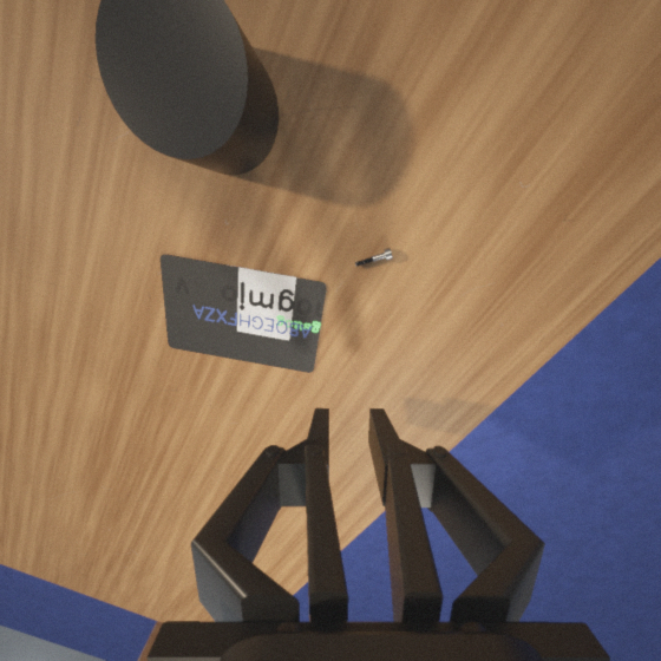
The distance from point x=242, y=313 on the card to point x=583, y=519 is 80.5 inches.
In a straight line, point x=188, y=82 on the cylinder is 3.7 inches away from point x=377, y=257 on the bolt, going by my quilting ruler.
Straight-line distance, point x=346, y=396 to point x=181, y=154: 5.7 inches.
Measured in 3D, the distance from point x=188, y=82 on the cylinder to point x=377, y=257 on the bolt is 3.7 inches.
